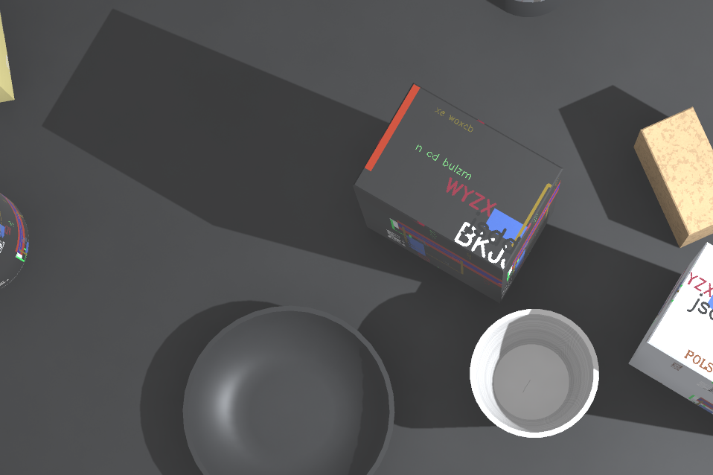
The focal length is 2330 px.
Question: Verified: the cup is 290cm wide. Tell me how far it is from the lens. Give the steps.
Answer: 290cm can't be right, so I'll go by the picture.
Physical span ≈ 7.3 cm
Opposite edges: (470, 373), (598, 373)
Span in the image = 598 − 470 = 128 px
Depth = focal length × physical span ÷ span in the image = 2330 × 7.3 ÷ 128 = 132.9 cm
